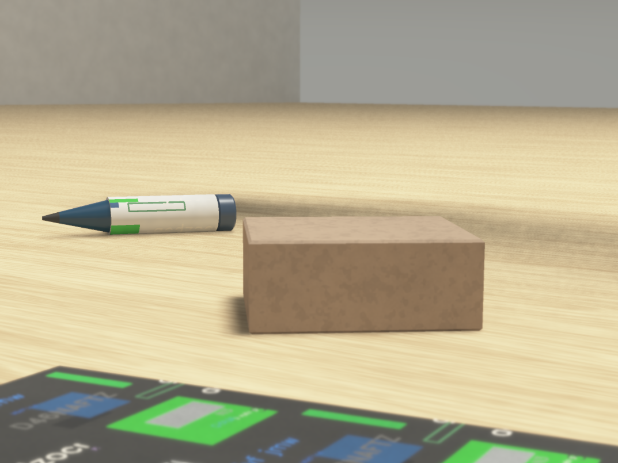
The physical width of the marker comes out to 17 millimeters.
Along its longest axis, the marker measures 89 millimeters.
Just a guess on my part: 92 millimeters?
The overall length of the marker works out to 89 millimeters.
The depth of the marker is 528 millimeters.
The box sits 320 millimeters from the camera.
